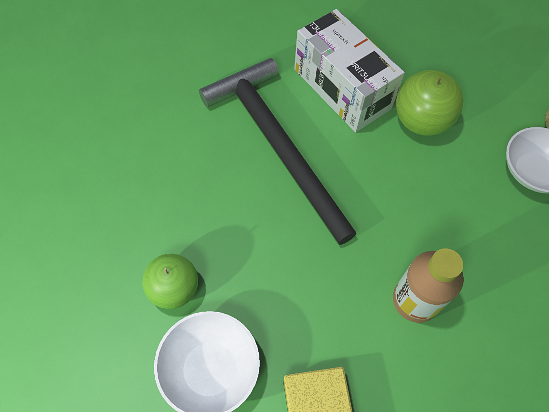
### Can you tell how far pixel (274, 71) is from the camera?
29.8 inches

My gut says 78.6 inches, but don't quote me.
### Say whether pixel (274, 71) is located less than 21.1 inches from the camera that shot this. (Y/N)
N

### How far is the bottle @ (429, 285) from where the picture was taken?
21.5 inches

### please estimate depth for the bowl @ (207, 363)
23.4 inches

